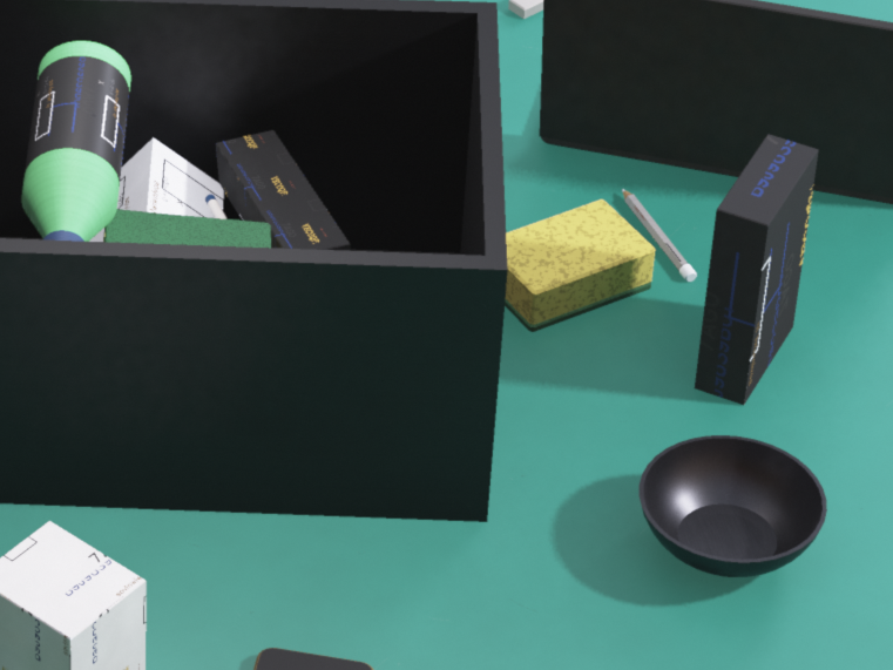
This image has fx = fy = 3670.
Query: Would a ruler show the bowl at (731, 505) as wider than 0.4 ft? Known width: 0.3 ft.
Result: no
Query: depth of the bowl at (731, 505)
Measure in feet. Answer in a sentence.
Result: That's 6.1 ft.
